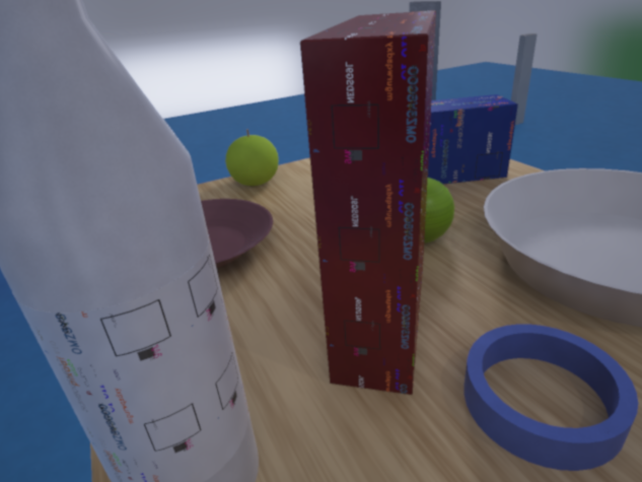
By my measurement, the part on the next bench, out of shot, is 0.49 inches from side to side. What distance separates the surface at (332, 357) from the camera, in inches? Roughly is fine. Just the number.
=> 12
